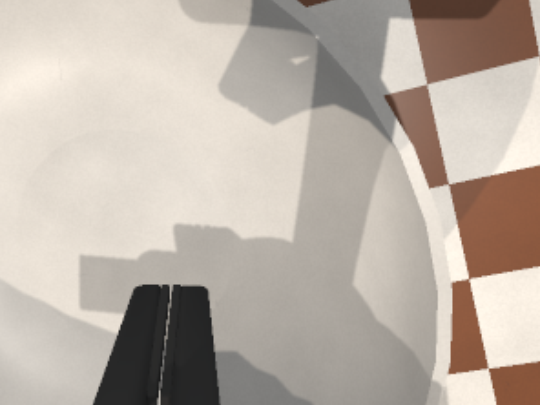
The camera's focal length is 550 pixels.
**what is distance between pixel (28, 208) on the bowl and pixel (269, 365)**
~0.095 m

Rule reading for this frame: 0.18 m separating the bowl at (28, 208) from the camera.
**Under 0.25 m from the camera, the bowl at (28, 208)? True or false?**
True

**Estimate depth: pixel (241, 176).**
That's 0.169 m.

